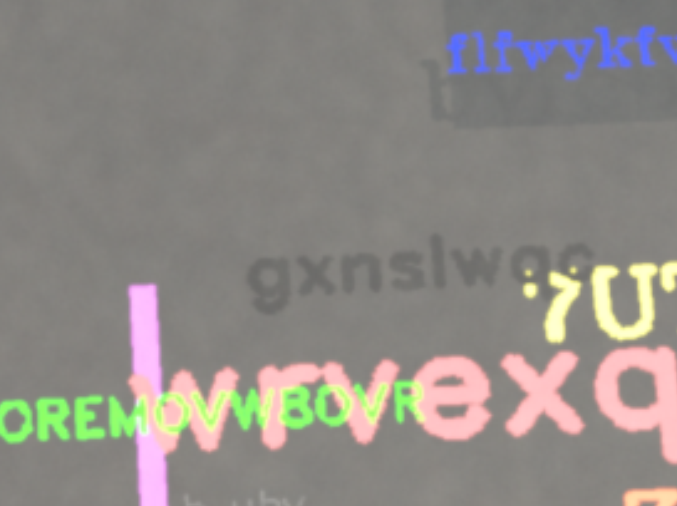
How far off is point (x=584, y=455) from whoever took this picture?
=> 0.466 metres
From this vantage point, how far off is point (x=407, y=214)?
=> 0.478 metres
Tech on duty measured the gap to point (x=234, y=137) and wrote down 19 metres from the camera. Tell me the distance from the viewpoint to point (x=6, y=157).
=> 0.478 metres
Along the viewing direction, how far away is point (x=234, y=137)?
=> About 0.48 metres, going by the photo. Is 19 metres a typo?
